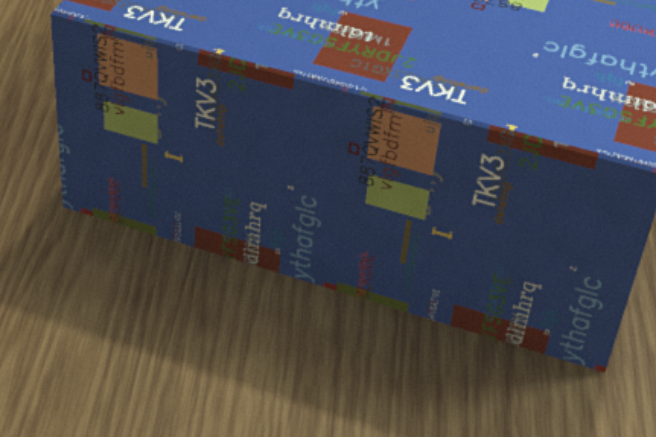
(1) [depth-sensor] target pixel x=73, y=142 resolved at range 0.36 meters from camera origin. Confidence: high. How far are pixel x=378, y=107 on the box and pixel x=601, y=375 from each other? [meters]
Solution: About 0.09 meters
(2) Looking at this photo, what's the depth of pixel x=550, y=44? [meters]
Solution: About 0.34 meters
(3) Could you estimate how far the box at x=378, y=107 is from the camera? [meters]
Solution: About 0.32 meters
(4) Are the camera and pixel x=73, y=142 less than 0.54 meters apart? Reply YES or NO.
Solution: YES
